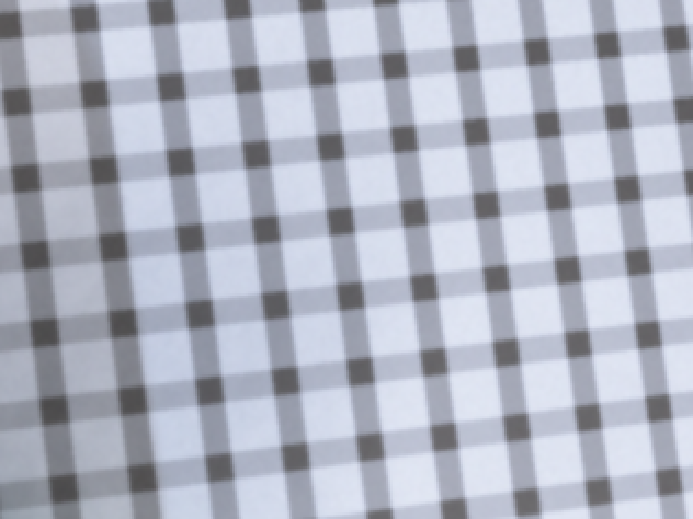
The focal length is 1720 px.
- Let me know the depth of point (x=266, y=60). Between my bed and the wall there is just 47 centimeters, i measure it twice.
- 22.9 centimeters
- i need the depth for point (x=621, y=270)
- 23.5 centimeters
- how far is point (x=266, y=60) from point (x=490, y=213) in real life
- 3.6 centimeters
